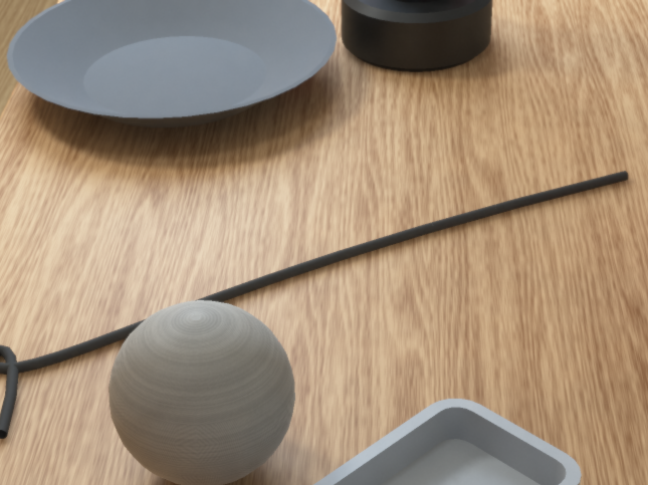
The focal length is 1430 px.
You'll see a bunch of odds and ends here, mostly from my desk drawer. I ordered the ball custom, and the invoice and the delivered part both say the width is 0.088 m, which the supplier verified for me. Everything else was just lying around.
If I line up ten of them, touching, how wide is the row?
Going by the figure you gave, it's 0.88 m.

